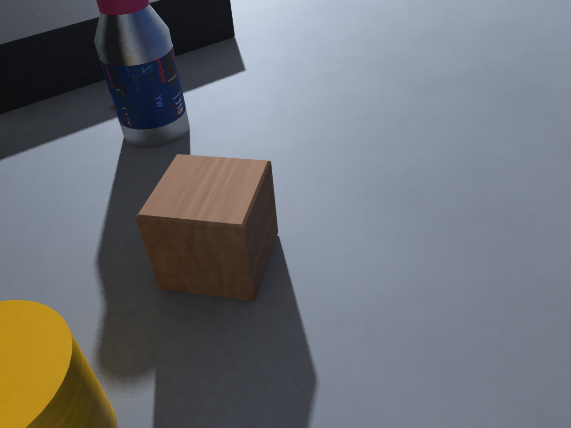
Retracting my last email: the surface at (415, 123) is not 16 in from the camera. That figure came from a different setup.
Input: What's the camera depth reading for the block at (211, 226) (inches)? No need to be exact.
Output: around 8 in
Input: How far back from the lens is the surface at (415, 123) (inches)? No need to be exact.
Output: around 14 in
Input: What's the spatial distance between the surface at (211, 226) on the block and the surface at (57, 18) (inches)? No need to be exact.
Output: around 12 in
